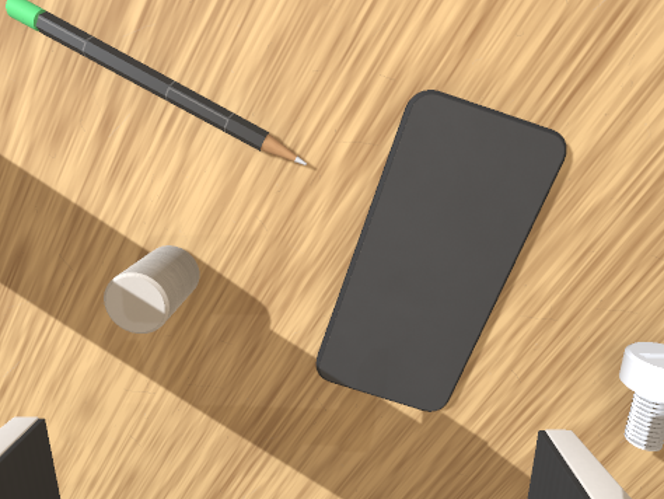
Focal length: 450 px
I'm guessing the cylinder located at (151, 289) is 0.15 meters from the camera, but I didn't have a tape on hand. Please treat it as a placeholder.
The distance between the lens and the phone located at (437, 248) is 0.2 meters.
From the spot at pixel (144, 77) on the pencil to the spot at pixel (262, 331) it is 0.13 meters.
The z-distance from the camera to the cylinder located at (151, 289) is 0.18 meters.
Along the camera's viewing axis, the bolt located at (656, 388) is 0.2 meters out.
